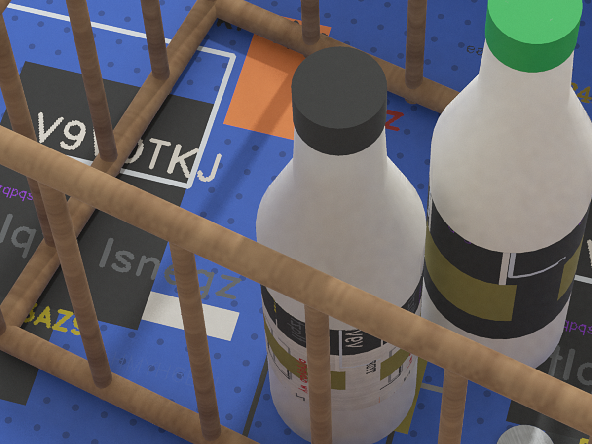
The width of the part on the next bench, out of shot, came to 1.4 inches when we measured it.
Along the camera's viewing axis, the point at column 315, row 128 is 25 inches out.
